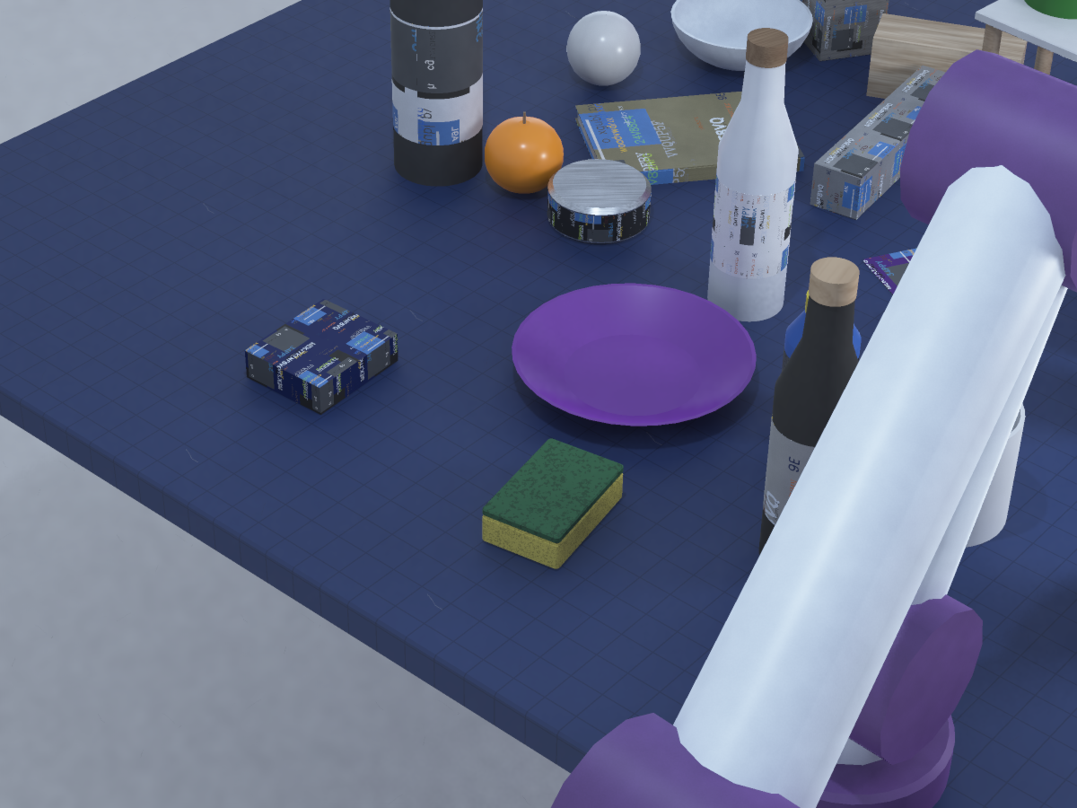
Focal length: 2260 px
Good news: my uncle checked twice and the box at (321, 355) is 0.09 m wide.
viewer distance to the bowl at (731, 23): 2.08 m
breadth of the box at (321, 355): 0.09 m
